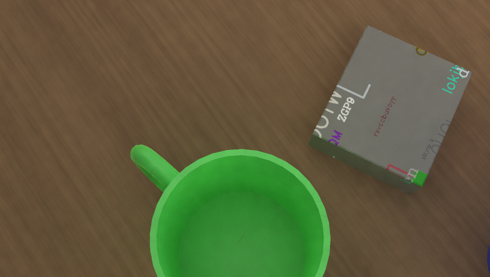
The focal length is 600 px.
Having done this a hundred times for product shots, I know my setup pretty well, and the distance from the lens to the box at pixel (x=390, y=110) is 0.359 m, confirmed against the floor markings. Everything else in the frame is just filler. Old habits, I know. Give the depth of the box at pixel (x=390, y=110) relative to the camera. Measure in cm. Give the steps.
Depth = 35.9 cm, as given
So the depth is 35.9 cm.
